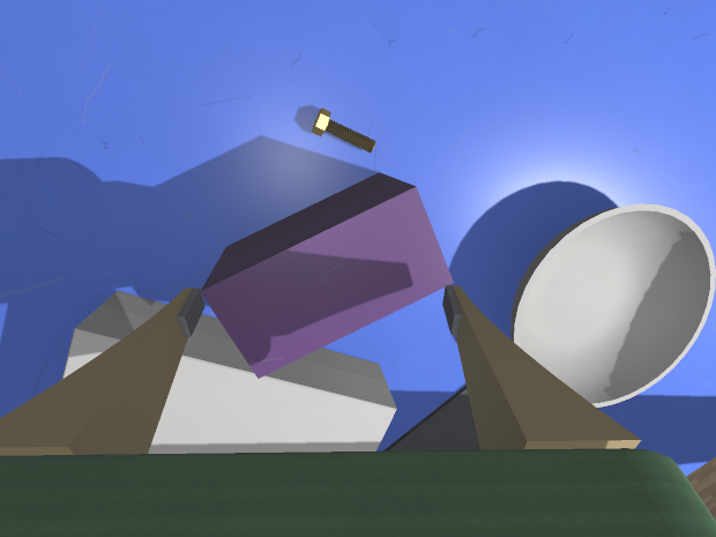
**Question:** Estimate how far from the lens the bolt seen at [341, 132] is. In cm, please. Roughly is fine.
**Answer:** 16

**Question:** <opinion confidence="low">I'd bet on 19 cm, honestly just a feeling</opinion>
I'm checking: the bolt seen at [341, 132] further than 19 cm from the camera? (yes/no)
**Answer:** no

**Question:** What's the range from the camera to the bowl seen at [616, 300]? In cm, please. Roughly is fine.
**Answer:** 22

